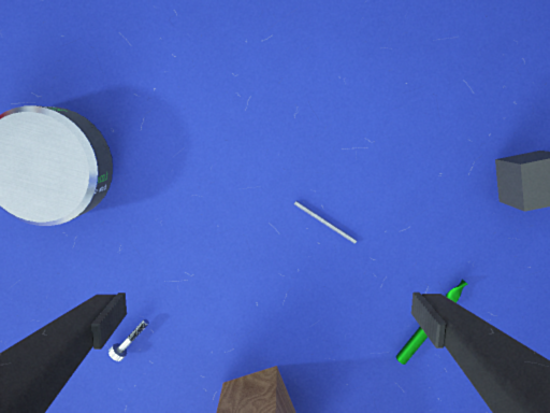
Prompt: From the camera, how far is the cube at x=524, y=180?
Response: 275 mm

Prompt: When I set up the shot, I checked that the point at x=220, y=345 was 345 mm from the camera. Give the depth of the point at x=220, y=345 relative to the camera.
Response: 345 mm

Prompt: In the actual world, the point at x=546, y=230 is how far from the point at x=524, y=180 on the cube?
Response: 71 mm

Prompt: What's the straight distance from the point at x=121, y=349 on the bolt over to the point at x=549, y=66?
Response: 398 mm

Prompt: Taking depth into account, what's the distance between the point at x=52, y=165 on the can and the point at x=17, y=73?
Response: 83 mm

